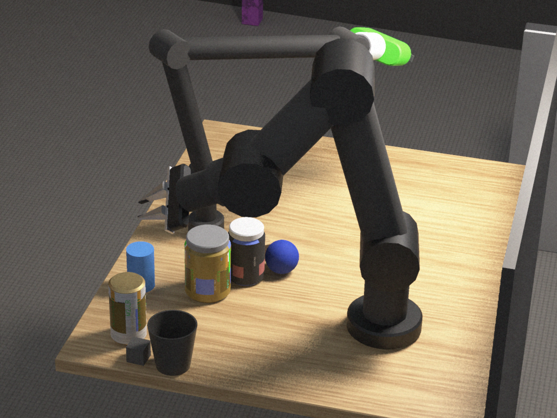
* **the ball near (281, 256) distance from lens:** 2.93 metres.
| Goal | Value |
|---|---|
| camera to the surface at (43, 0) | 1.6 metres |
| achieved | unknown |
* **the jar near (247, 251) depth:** 2.89 metres.
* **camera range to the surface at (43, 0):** 5.93 metres.
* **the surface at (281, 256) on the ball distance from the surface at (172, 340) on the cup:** 0.38 metres.
